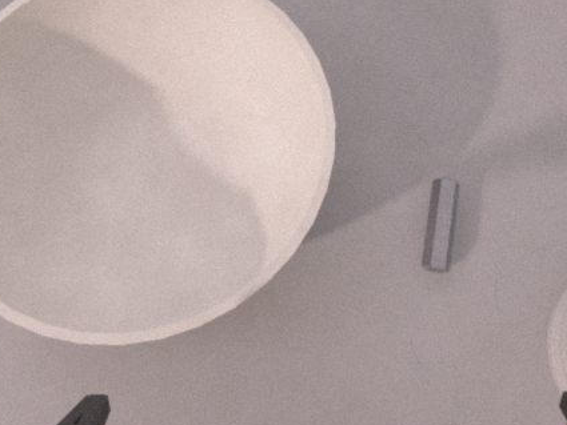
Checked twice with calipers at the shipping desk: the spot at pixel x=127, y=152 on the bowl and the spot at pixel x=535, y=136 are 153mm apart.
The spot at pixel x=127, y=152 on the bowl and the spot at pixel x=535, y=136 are 153mm apart.
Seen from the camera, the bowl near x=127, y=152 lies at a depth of 218mm.
